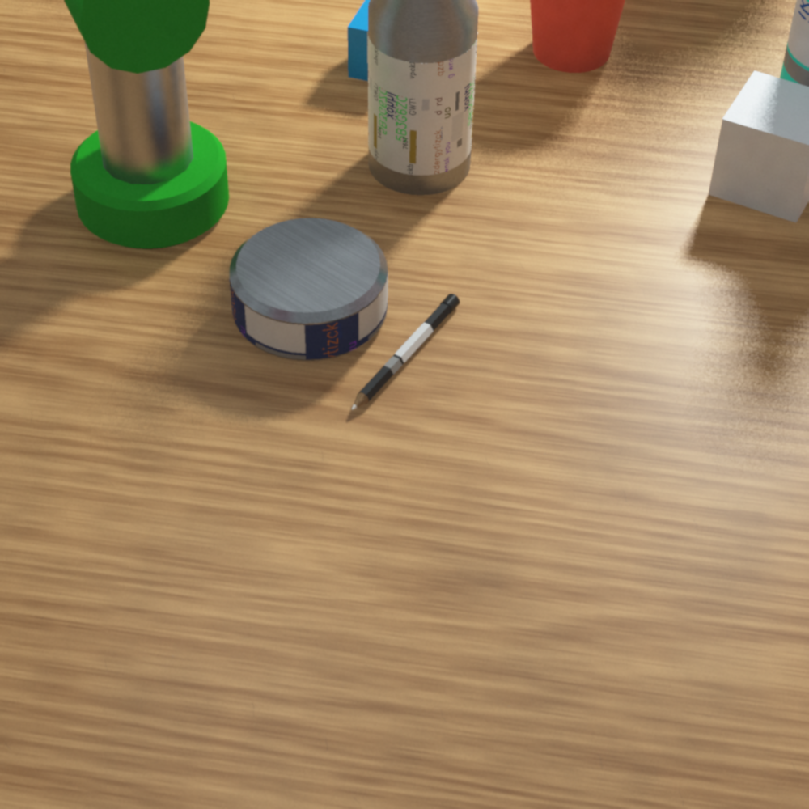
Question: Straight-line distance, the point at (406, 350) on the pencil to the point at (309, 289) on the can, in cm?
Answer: 6.1 cm.

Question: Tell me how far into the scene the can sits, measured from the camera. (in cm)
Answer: 83.9 cm.

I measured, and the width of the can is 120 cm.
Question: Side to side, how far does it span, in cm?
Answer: I think there's been a mix-up: it looks like 8.3 cm, not 120 cm.

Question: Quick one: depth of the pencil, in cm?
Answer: 84.8 cm.

